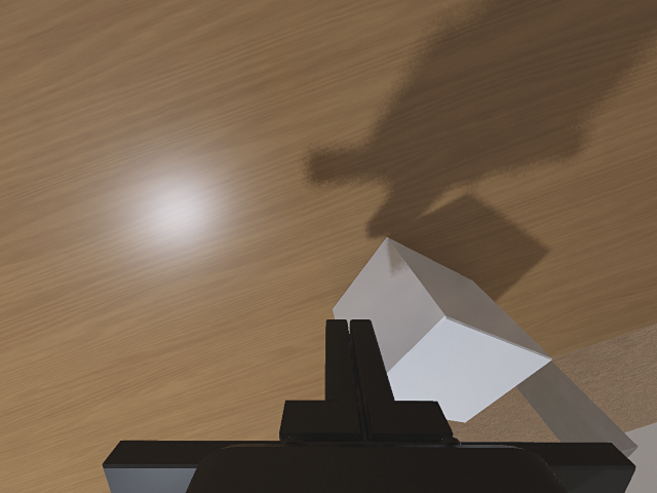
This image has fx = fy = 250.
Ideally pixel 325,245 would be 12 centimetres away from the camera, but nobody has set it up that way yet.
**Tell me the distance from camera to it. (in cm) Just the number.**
15.6

